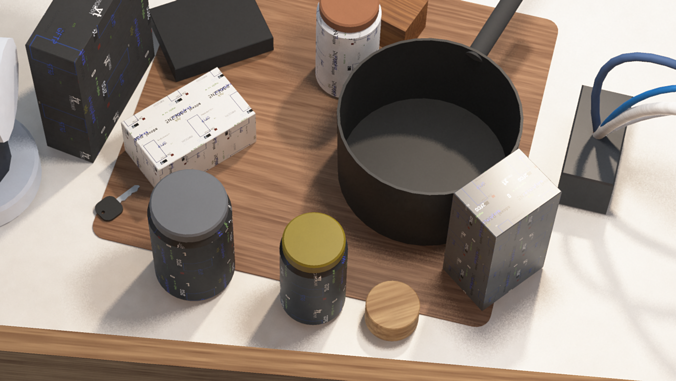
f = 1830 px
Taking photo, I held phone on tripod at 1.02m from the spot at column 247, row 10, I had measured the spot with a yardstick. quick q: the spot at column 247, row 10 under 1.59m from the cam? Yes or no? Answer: Yes
